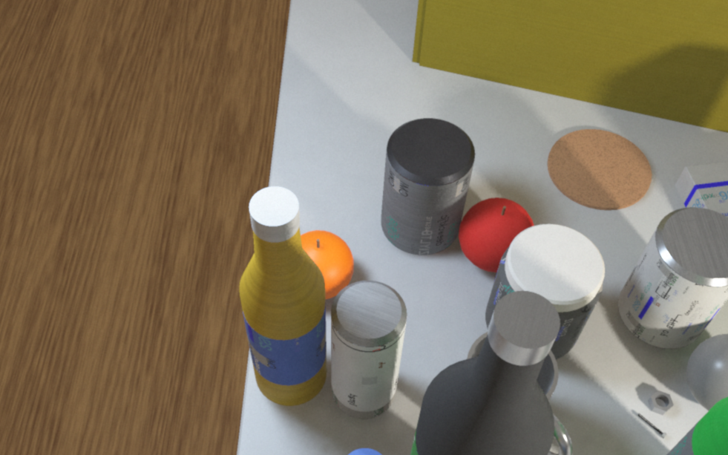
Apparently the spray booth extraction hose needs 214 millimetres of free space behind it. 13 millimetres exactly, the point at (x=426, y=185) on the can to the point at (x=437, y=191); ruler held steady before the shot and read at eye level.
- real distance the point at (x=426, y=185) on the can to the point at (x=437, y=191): 13 millimetres
